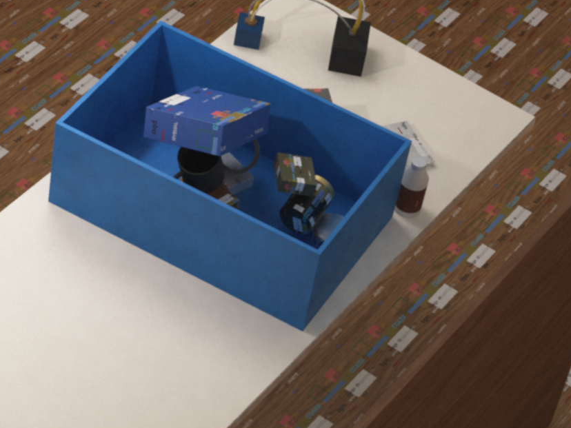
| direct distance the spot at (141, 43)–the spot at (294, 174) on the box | 0.4 m |
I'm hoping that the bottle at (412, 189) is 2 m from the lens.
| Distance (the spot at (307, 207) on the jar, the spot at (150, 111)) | 0.4 m |
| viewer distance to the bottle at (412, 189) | 4.4 m |
